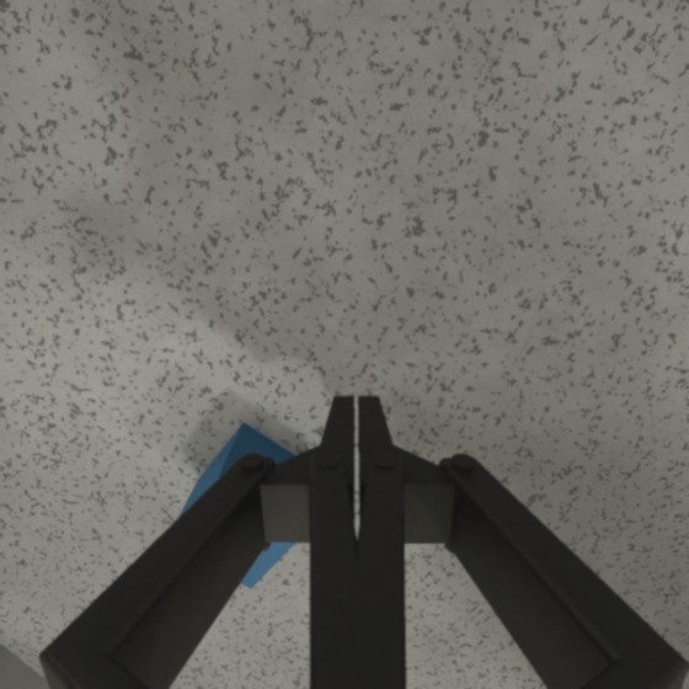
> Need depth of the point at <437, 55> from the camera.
Roughly 3.9 in.
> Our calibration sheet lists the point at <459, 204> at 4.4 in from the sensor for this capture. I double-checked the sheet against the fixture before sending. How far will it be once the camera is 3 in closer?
Going by the figure you gave, it's 1.4 in.
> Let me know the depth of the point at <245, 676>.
Depth: 7.2 in.
